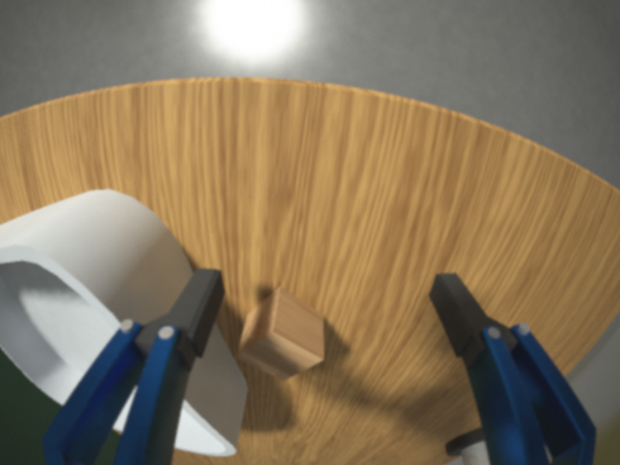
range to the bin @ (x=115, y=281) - 8 centimetres
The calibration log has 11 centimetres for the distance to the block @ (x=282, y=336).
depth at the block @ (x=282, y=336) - 11 centimetres
